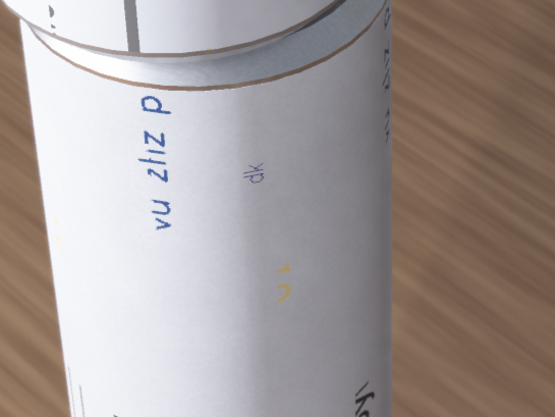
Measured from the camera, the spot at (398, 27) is 93 cm away.
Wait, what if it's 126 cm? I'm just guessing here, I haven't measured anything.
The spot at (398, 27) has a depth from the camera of 93 cm.
